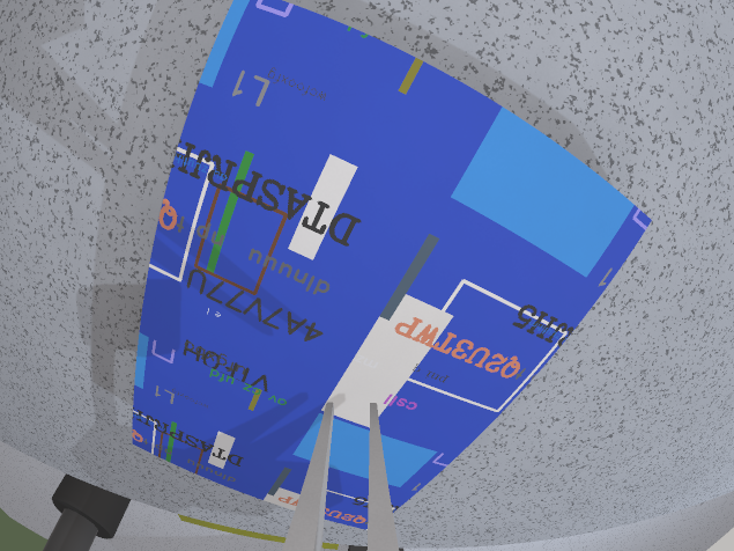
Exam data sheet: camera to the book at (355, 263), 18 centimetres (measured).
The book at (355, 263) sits 18 centimetres from the camera.
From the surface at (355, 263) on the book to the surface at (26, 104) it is 25.2 centimetres.
